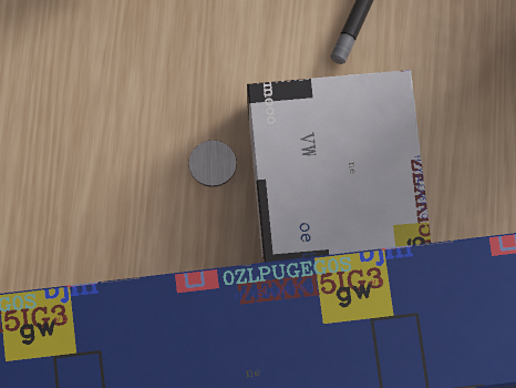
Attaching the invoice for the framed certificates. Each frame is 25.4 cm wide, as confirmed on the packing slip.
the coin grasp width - 2.2 cm
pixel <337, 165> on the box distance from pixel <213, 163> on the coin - 6.2 cm
